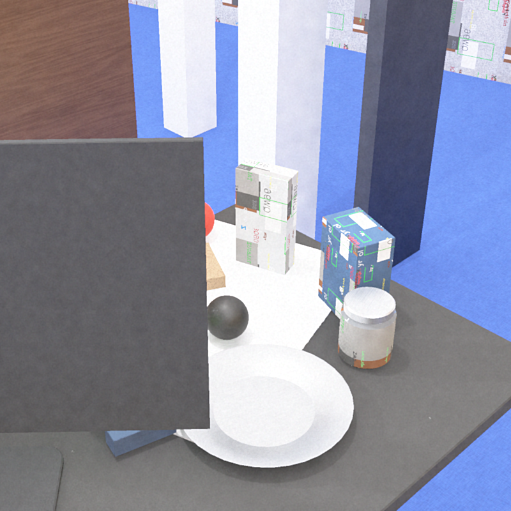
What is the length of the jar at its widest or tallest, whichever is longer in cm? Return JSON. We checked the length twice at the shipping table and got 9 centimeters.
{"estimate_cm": 9}
